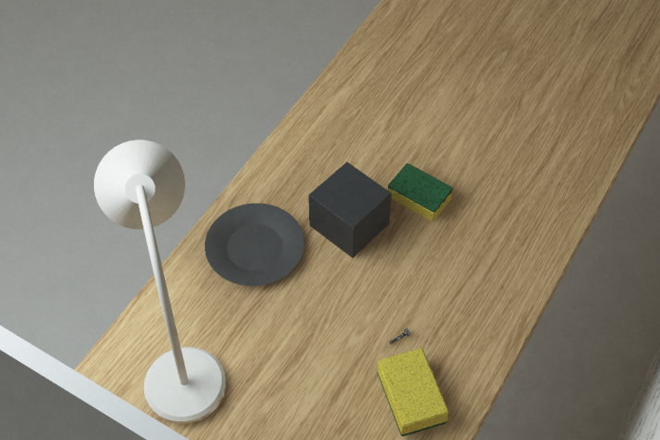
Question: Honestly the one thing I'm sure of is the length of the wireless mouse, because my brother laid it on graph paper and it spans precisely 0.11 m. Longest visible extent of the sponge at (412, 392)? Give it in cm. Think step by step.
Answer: Distance from the camera ≈ 144.5 cm
Opposite edges: (398, 355), (426, 428)
Size in the image = sqrt((426 - 398)^2 + (428 - 355)^2) = 78 px
Focal length ≈ 1030 px
Physical size = distance from the camera * size in the image / focal length = 144.5 * 78 / 1030 = 10.9 cm
